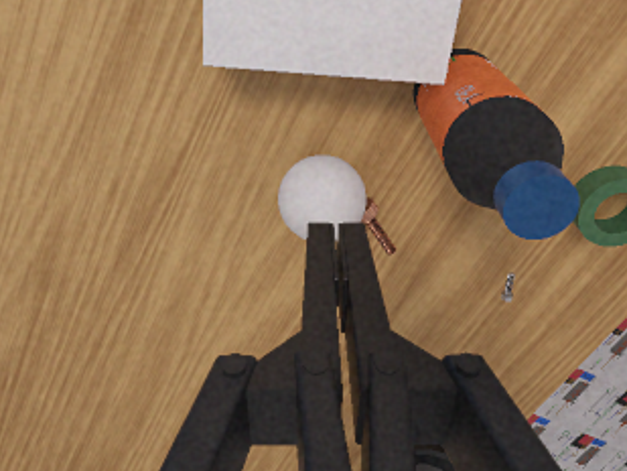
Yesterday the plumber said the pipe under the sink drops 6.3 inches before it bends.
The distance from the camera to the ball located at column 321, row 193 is 13.3 inches.
